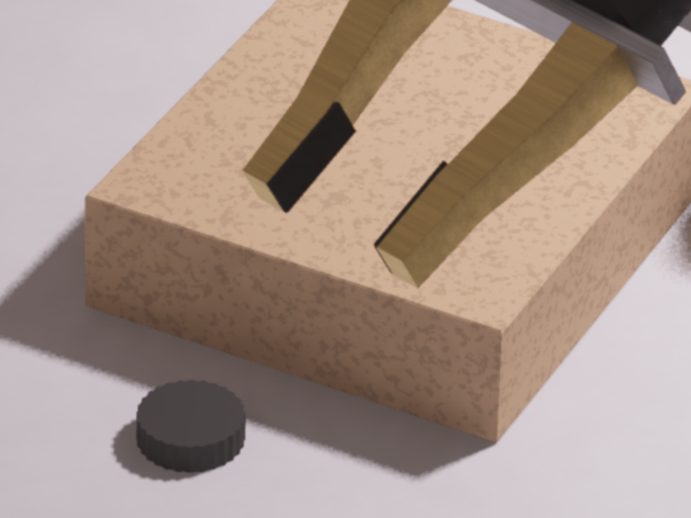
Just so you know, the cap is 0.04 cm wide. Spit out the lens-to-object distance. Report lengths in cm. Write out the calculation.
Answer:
0.04 cm can't be right, so I'll go by the picture.
Physical size ≈ 4.1 cm
Opposite edges: (136, 426), (244, 426)
Apparent size = 244 - 136 = 108 px
Focal length ≈ 5420 px
Depth = focal length · physical size / apparent size = 5420 · 4.1 / 108 = 205.8 cm
